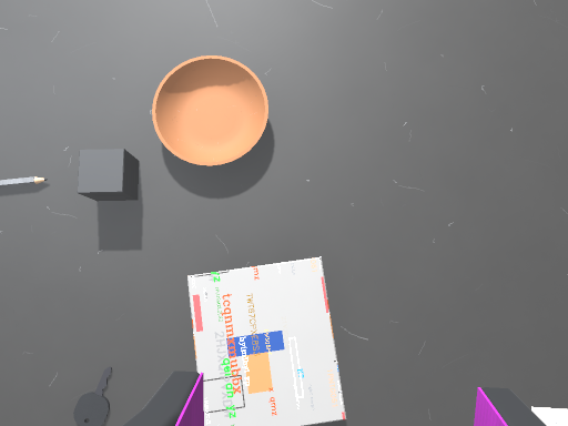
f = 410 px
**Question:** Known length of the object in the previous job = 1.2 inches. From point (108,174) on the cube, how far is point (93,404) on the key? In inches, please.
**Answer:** 7.5 inches

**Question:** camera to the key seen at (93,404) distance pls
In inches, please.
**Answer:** 13.3 inches

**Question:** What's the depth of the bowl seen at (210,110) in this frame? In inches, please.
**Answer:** 14.8 inches

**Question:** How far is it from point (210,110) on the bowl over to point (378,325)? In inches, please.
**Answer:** 9.7 inches

